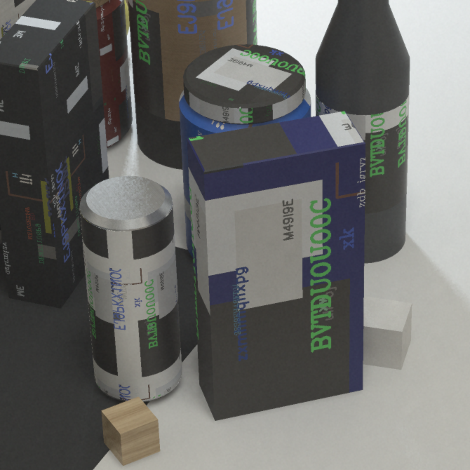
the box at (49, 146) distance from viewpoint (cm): 123.7
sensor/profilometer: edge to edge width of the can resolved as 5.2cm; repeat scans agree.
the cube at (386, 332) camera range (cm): 124.2
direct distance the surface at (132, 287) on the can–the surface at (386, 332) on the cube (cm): 16.5
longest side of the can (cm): 13.5
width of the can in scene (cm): 5.2
